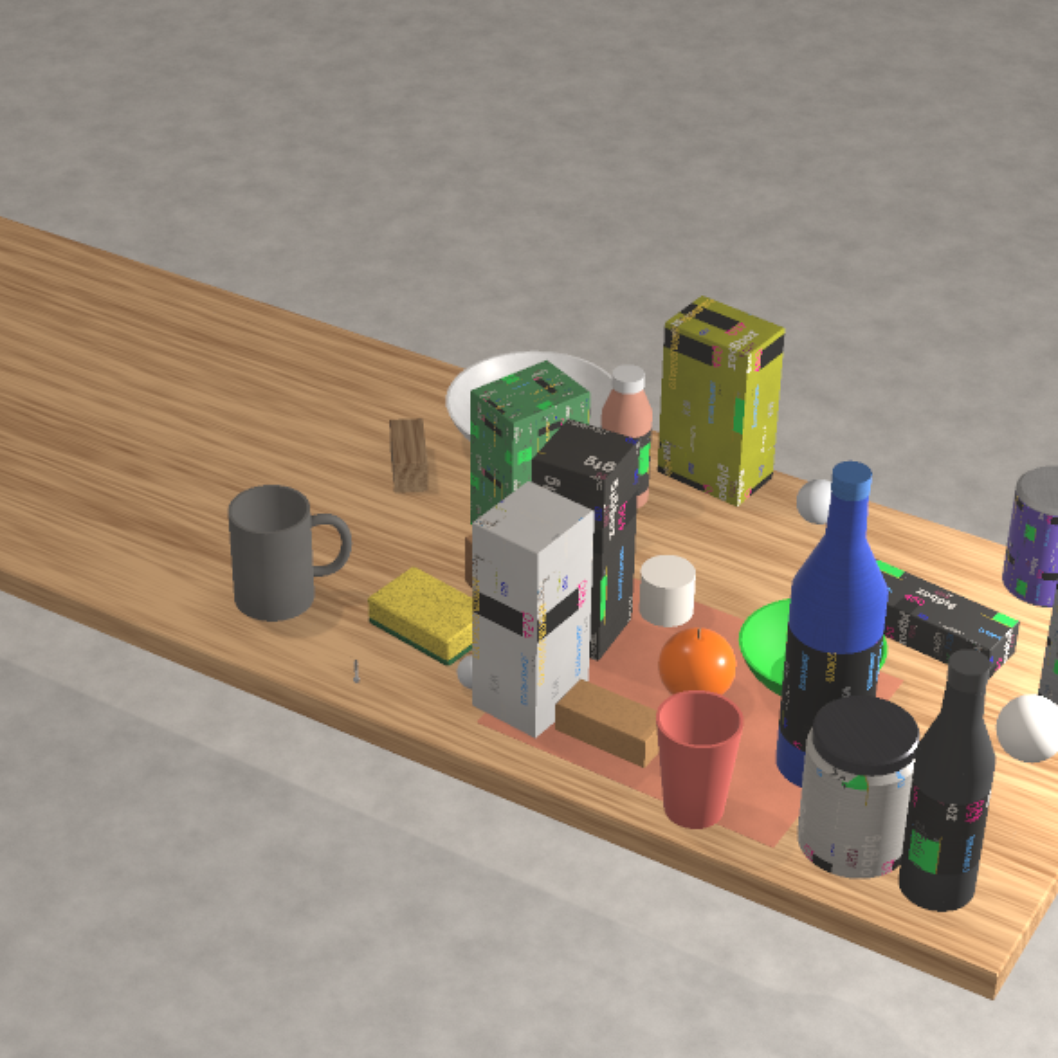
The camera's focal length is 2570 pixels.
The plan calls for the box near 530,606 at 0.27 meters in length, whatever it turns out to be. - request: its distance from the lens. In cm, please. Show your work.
True size ≈ 21.8 cm
Opposite edges: (526, 732), (534, 483)
Size in pixels = √((534 − 526)² + (732 − 483)²) = 249 px
Depth = focal length × true size / size in pixels = 2570 × 21.8 / 249 = 225.0 cm
